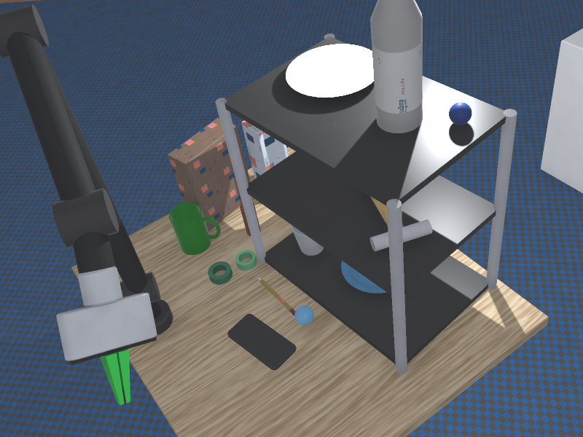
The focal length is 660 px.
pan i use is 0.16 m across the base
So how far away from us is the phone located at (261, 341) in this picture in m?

1.35 m

